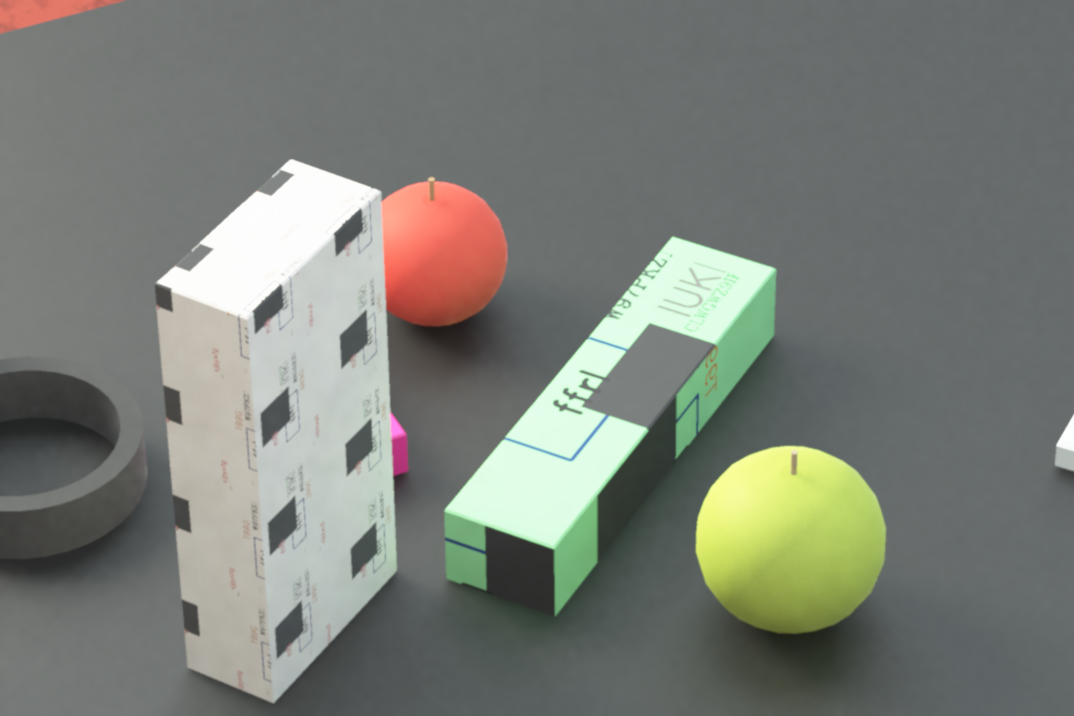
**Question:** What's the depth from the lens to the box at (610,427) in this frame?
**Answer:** 1.56m.

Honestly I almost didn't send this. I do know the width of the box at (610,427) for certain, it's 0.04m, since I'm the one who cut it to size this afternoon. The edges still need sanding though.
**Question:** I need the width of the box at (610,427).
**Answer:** 0.04m.

